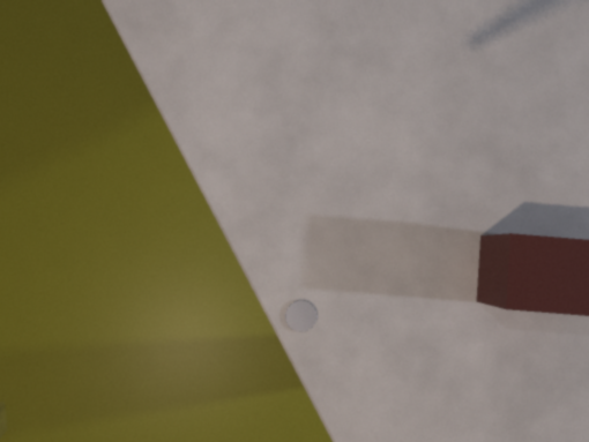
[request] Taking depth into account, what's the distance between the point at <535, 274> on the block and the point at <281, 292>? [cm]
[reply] approximately 18.4 cm
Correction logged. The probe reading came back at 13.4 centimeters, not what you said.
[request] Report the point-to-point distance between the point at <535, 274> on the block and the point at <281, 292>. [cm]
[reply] 13.4 cm
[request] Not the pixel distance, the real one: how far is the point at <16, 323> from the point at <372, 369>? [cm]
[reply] approximately 83.7 cm
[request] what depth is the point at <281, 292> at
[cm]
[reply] approximately 31.3 cm
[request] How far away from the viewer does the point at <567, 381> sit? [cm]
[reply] approximately 31.4 cm
